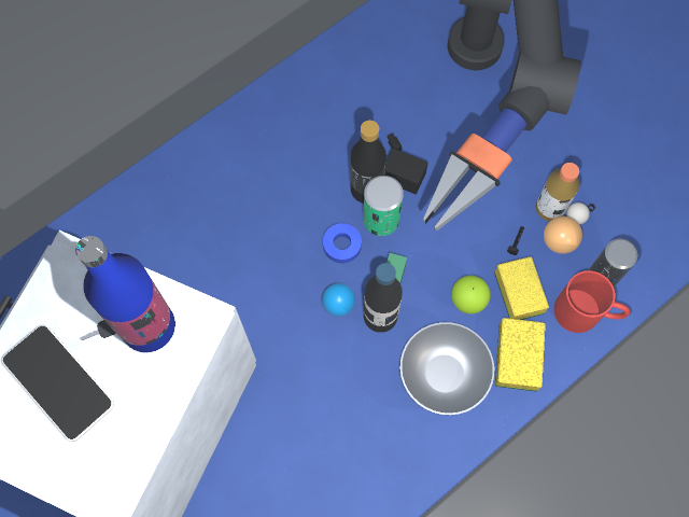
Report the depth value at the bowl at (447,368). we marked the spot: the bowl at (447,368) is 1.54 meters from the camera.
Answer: 1.54 meters
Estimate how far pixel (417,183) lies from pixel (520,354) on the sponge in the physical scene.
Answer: 0.35 meters
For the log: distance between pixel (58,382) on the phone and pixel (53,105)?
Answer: 1.61 meters
